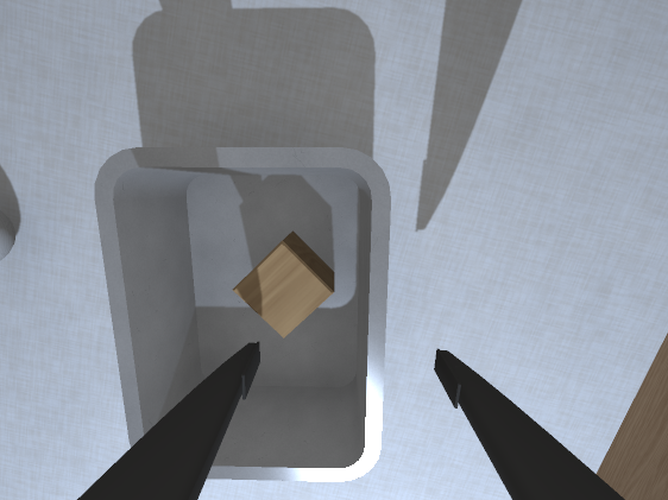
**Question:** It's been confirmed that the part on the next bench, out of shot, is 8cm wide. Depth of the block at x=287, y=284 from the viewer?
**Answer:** ~13.7cm.

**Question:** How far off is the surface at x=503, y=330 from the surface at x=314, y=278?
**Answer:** ~13.1cm.

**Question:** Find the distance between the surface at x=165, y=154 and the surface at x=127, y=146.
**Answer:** ~8.2cm.

